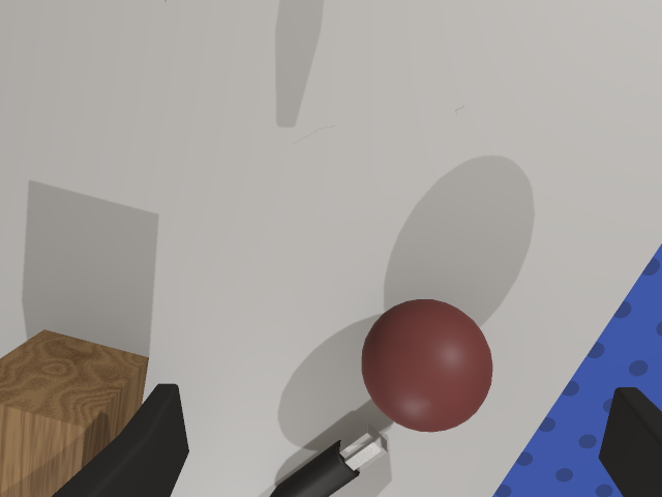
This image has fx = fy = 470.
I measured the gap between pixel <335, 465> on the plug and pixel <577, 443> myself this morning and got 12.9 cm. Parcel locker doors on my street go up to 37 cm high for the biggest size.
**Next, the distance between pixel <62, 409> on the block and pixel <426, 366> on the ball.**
approx. 15.7 cm

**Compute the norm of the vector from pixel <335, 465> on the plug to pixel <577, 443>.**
12.9 cm

